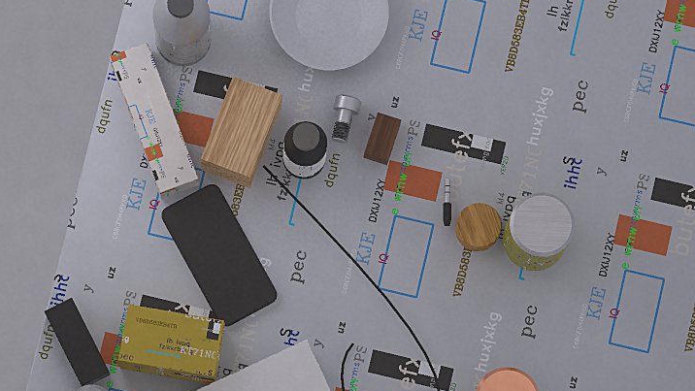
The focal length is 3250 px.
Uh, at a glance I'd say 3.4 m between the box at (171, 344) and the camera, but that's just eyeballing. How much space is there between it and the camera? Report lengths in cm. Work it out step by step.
Real size ≈ 7.3 cm
Opposite edges: (166, 375), (177, 312)
Apparent size = √((177 − 166)² + (375 − 312)²) = 64 px
Distance from the camera = focal length × real size / apparent size = 3250 × 7.3 / 64 = 370.7 cm
